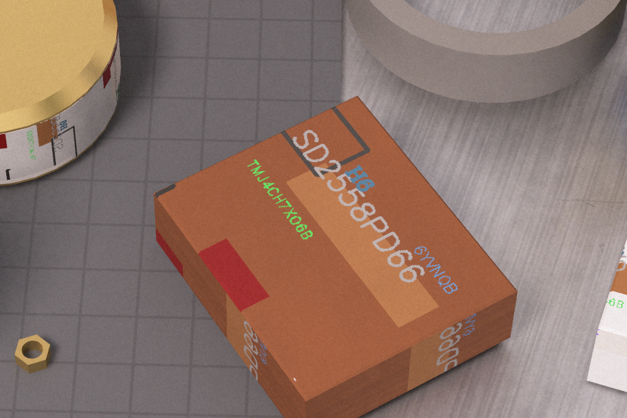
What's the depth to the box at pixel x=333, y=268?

69.7cm.

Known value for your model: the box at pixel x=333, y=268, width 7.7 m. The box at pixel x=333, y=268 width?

That 7.7 m doesn't fit this picture. I'd estimate 7.7cm.

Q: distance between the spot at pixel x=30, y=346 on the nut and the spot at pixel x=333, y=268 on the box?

9.5cm.

